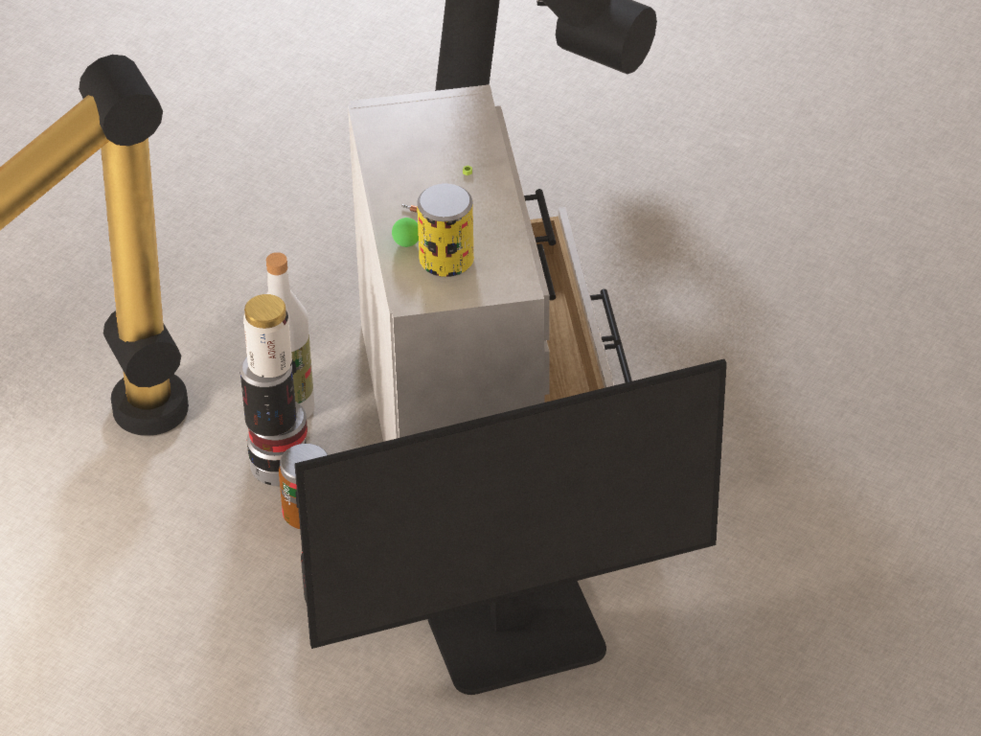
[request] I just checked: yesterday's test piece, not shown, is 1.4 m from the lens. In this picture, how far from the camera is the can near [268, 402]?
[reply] 4.31 m
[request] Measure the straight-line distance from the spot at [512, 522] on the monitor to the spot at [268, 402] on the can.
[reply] 0.45 m
